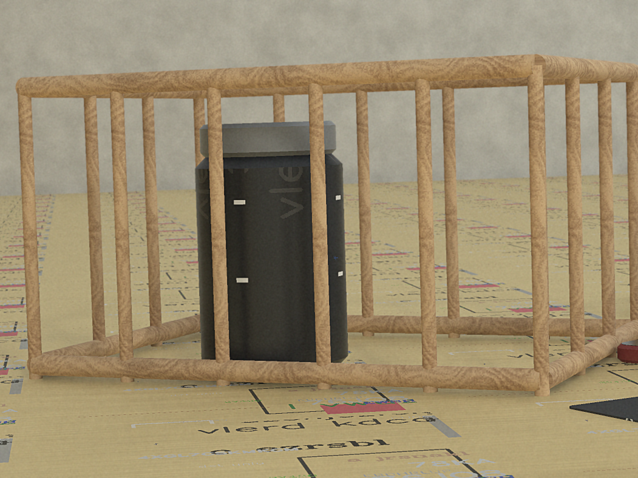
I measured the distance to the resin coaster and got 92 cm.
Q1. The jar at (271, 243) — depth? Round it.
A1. About 77 cm

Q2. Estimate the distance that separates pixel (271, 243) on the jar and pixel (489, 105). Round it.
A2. About 266 cm

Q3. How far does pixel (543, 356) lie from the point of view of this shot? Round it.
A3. About 71 cm

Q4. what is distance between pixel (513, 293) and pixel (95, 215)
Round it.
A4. About 37 cm

